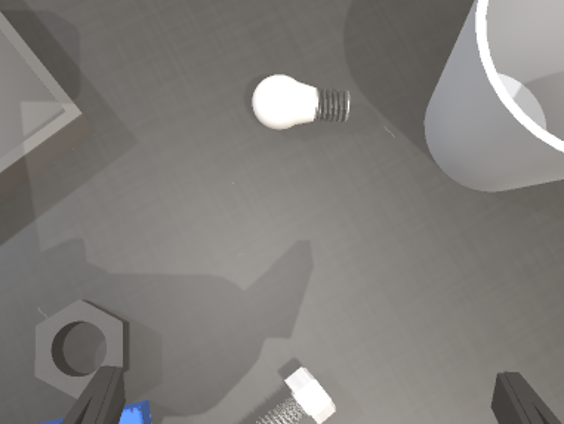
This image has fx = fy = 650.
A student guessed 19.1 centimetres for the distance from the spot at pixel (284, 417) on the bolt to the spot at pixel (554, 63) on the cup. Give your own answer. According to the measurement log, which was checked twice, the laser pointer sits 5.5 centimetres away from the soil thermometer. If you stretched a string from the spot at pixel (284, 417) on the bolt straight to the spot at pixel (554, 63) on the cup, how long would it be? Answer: Looks like 17.9 centimetres.
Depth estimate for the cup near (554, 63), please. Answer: The cup near (554, 63) sits about 26.8 centimetres away.
